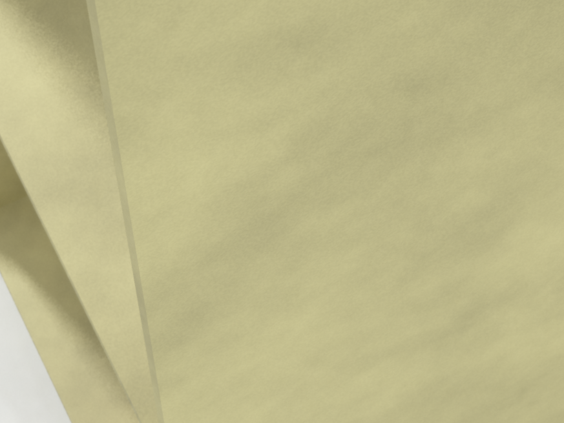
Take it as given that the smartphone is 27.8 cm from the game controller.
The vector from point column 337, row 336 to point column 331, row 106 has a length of 14.2 cm.
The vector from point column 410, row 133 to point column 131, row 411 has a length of 53 cm.
